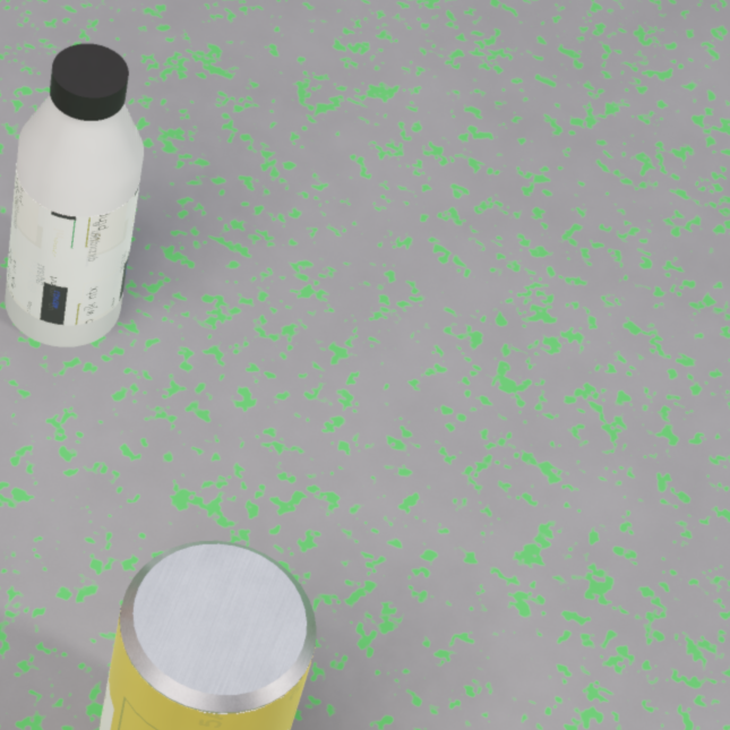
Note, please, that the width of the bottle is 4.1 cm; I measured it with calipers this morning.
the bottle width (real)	4.1 cm
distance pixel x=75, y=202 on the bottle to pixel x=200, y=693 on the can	20 cm
